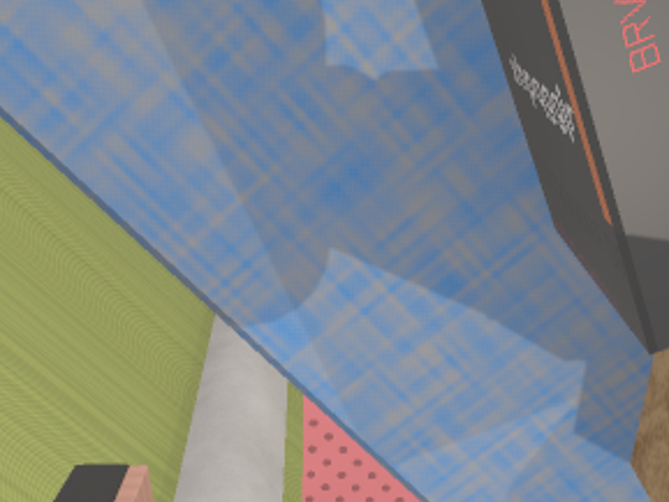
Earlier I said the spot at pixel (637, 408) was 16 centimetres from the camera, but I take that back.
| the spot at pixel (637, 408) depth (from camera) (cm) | 14 |
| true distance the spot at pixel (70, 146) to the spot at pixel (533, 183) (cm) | 7 |
